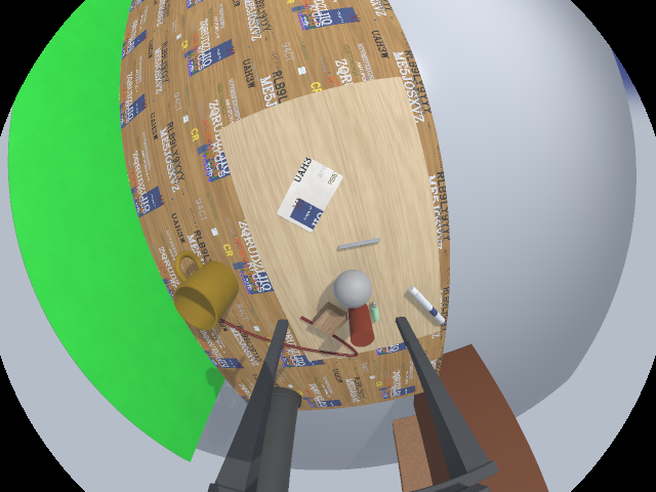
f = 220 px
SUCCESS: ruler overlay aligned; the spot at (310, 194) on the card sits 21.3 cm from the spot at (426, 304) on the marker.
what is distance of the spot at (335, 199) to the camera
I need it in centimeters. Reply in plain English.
Depth: 23.6 cm.
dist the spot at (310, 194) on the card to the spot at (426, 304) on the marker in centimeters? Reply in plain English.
Straight line: 21.3 cm.
